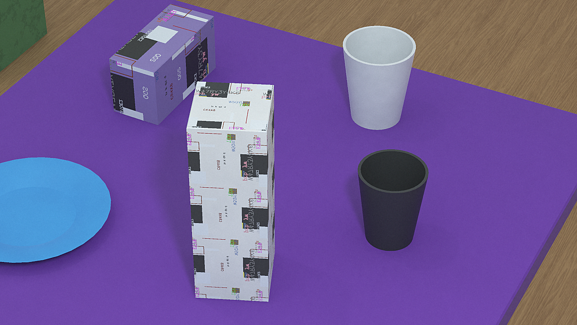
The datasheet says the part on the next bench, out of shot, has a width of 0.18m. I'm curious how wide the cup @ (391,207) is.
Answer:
About 0.06m.
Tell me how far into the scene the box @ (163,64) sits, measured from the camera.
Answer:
About 1.54m.
